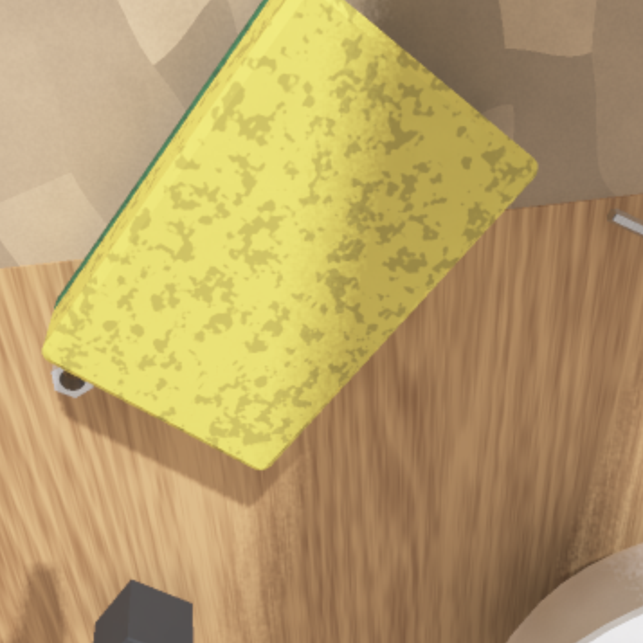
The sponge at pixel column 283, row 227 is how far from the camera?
The sponge at pixel column 283, row 227 has a depth from the camera of 159 mm.

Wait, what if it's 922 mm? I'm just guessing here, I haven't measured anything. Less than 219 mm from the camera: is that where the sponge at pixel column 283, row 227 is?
yep

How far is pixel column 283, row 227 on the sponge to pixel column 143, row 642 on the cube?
A straight line from pixel column 283, row 227 on the sponge to pixel column 143, row 642 on the cube would be 133 mm long.

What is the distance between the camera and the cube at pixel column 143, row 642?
The z-distance from the camera to the cube at pixel column 143, row 642 is 220 mm.

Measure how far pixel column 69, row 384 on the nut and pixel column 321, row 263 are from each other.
From pixel column 69, row 384 on the nut to pixel column 321, row 263 it is 77 mm.

